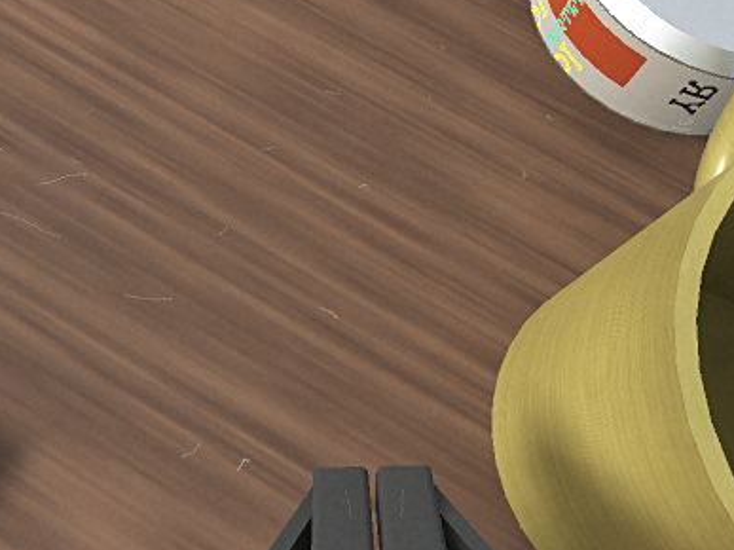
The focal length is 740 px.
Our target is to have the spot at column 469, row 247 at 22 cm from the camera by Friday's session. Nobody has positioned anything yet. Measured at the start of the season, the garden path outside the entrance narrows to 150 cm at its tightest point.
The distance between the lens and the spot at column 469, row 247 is 18.7 cm.
